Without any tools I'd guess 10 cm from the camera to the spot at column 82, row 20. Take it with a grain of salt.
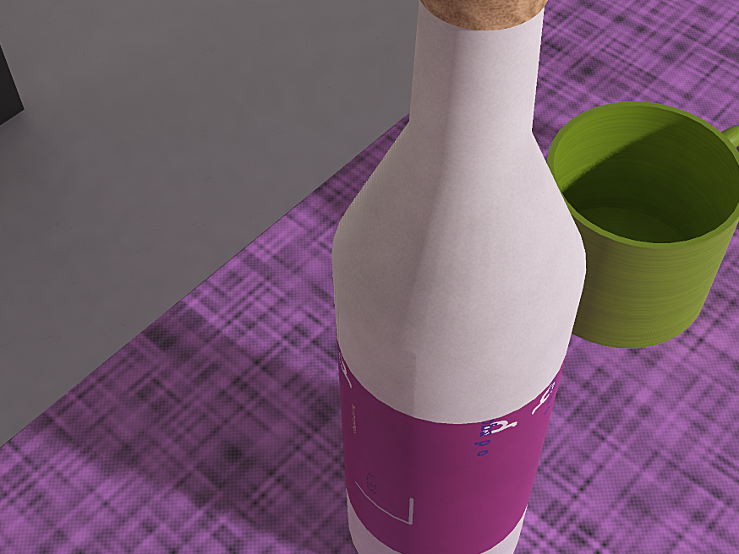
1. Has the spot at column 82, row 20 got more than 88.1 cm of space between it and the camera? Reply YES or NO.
YES
